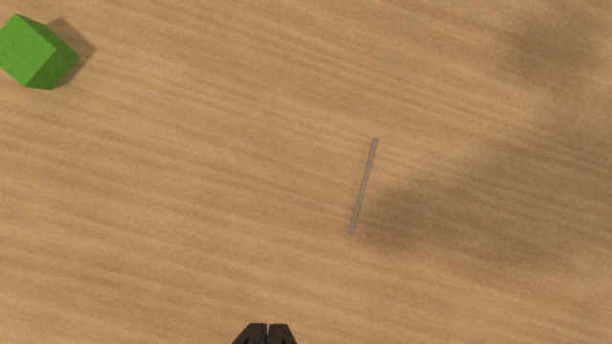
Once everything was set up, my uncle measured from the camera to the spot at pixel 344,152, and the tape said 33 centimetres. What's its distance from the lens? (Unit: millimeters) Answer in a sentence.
Measured from the camera, the spot at pixel 344,152 is 330mm away.
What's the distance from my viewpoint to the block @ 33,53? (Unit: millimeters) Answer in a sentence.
The distance from the camera to the block @ 33,53 is 279mm.
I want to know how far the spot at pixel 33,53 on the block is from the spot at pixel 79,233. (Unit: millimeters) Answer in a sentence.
The distance from the spot at pixel 33,53 on the block to the spot at pixel 79,233 is 134mm.
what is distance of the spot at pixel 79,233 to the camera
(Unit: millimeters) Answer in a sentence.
The z-distance from the camera to the spot at pixel 79,233 is 328mm.
